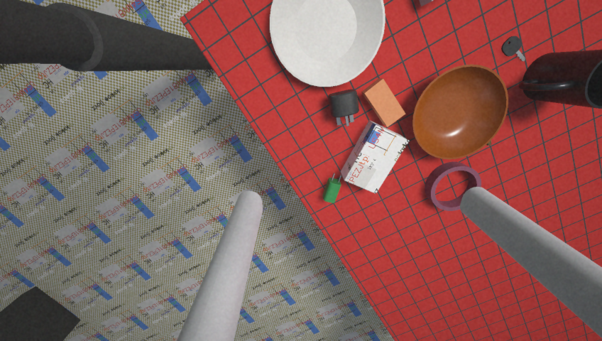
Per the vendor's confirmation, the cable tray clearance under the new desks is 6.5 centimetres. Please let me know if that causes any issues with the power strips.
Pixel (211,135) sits 117.8 centimetres from the camera.
